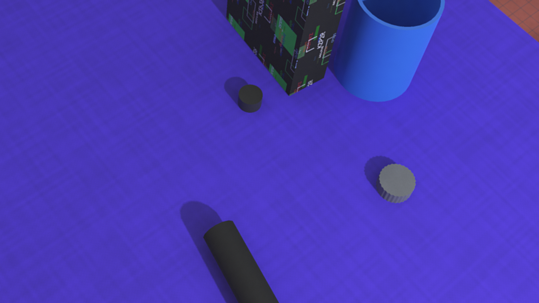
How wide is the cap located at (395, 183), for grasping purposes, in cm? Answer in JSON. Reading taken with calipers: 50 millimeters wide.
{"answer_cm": 5}
